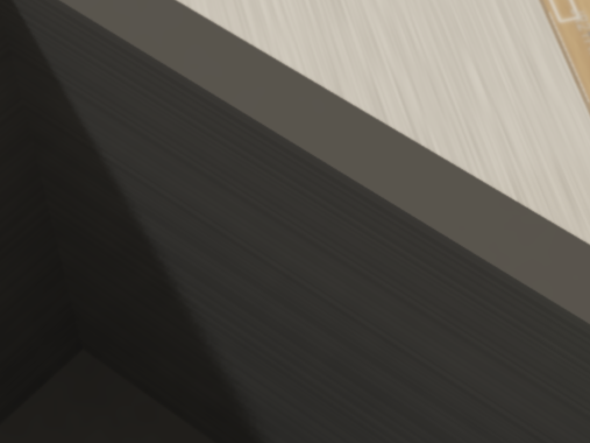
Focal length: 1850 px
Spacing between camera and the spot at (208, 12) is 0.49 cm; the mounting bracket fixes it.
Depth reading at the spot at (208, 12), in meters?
About 0.488 m, going by the photo. Is 0.49 cm a typo?
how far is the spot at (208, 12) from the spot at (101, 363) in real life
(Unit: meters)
About 0.115 m apart.
